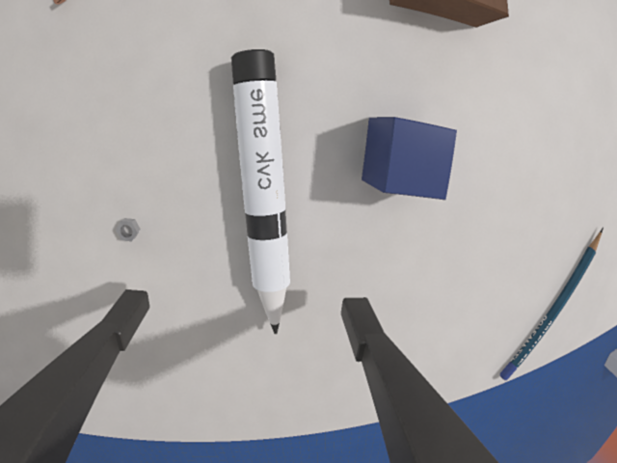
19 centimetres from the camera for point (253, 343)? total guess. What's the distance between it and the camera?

Approx. 17 centimetres.

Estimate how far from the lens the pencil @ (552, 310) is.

Approx. 20 centimetres.

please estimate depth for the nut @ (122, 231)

Approx. 13 centimetres.

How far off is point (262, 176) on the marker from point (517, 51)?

Approx. 16 centimetres.

